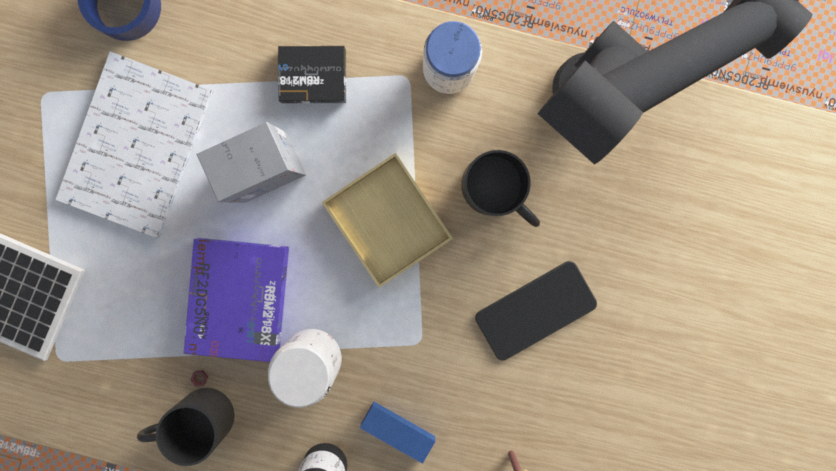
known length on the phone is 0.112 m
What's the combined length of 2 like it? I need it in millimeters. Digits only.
224

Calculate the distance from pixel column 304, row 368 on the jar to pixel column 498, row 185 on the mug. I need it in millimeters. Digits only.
260

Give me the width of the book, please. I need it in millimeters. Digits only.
106

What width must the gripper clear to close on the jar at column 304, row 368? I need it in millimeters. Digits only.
56

